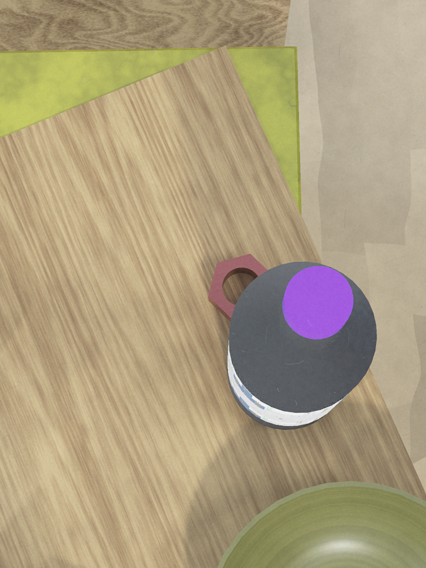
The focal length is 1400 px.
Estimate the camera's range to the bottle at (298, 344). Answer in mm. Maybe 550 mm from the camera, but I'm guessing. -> about 648 mm
